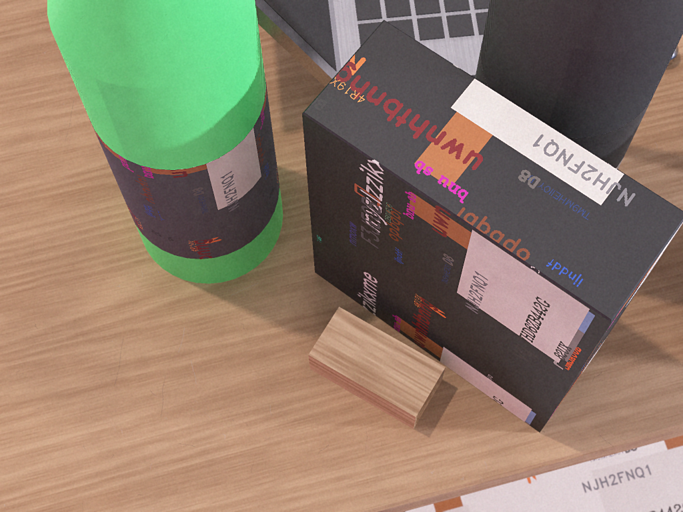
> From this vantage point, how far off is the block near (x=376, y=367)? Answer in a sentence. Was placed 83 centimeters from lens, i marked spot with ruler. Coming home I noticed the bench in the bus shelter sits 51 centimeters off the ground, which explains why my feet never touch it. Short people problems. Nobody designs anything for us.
The z-distance from the camera to the block near (x=376, y=367) is 83 centimeters.
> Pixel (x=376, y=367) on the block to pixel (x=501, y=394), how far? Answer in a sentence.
The straight-line distance between pixel (x=376, y=367) on the block and pixel (x=501, y=394) is 9.1 centimeters.
